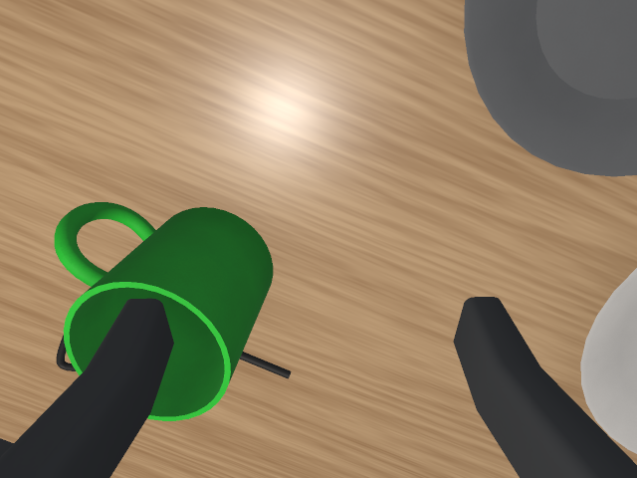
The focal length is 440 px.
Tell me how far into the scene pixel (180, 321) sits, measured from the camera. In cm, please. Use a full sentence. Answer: The distance between the lens and pixel (180, 321) is 29.9 cm.
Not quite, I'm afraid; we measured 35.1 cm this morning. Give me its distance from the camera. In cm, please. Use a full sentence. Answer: Along the camera's viewing axis, pixel (180, 321) is 35.1 cm out.
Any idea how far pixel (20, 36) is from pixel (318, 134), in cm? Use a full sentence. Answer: Measured point to point, pixel (20, 36) and pixel (318, 134) are 21.3 cm apart.
